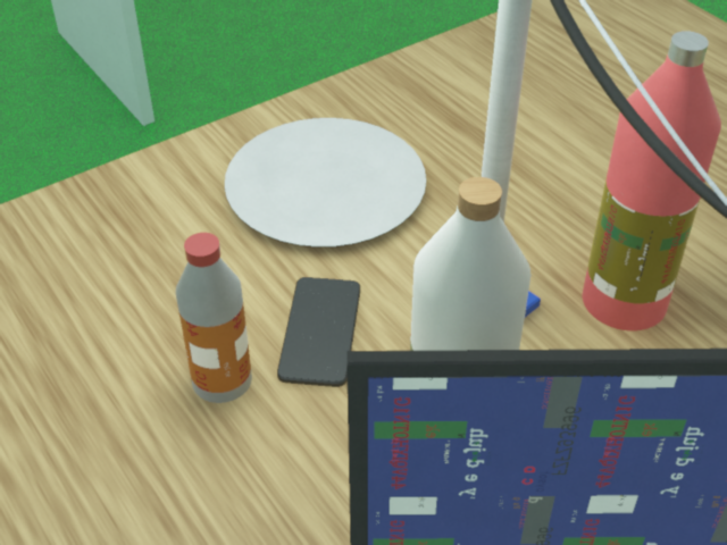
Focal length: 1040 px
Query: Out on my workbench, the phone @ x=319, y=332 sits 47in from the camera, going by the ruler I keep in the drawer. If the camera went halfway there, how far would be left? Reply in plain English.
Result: That would be 23.5in.
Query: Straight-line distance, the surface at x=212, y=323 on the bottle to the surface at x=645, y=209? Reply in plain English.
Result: I get 18.2in.
